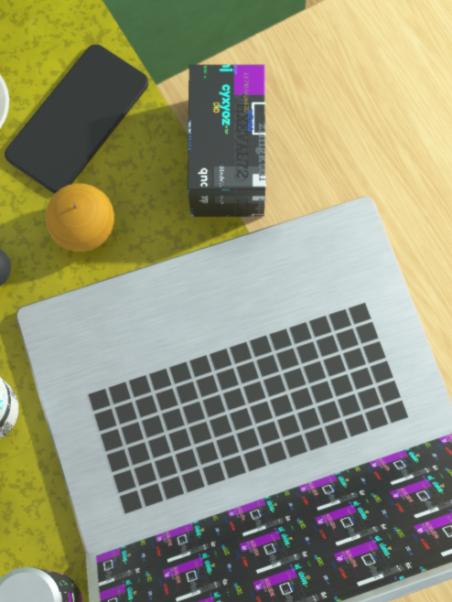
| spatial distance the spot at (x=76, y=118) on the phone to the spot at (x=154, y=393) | 278 millimetres |
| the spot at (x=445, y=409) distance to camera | 1045 millimetres |
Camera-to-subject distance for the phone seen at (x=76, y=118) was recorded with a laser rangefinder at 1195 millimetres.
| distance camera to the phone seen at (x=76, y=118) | 1195 millimetres |
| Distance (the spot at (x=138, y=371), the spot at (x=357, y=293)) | 224 millimetres |
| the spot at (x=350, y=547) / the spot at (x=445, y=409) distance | 212 millimetres |
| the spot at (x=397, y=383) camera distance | 1117 millimetres |
